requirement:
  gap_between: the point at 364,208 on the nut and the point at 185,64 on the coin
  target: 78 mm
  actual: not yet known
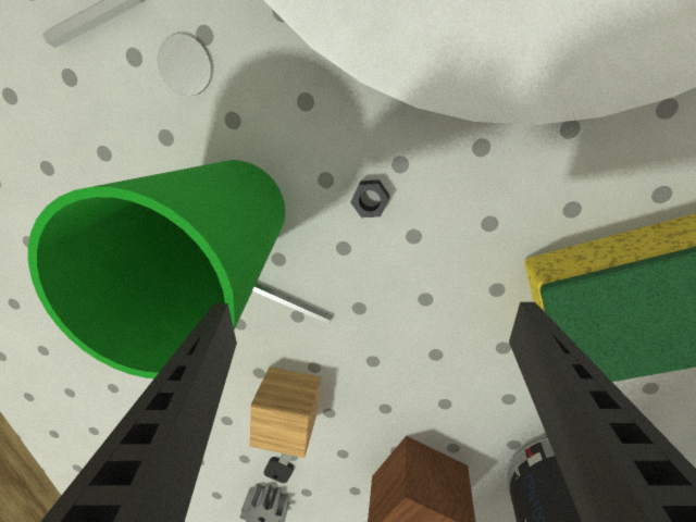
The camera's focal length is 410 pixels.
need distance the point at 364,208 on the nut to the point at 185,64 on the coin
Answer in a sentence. The distance from the point at 364,208 on the nut to the point at 185,64 on the coin is 104 mm.
